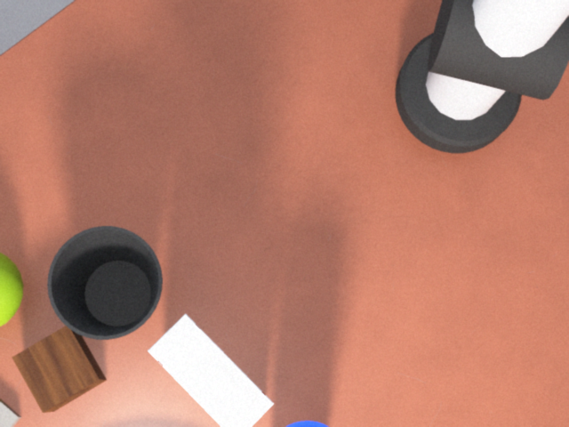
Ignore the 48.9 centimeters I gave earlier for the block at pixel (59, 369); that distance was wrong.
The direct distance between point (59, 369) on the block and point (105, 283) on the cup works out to 9.6 centimeters.
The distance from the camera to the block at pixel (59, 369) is 82.6 centimeters.
